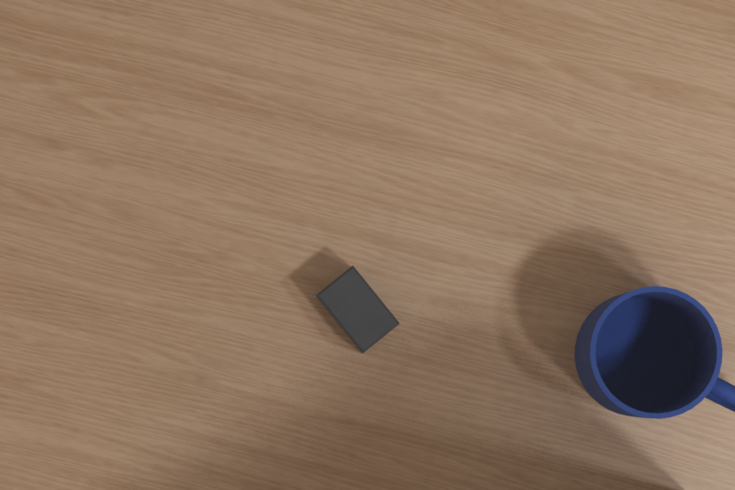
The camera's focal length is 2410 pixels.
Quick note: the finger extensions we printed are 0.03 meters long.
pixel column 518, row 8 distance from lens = 1.42 meters
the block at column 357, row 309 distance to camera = 1.37 meters
